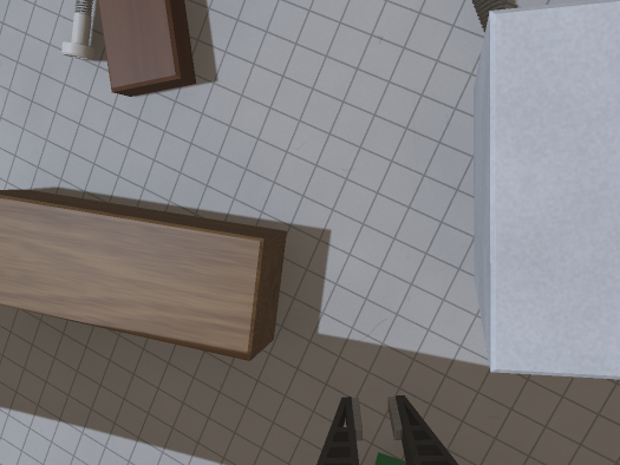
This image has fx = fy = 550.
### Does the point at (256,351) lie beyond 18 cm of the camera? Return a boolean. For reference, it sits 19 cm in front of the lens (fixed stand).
true

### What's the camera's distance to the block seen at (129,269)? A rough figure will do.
~19 cm

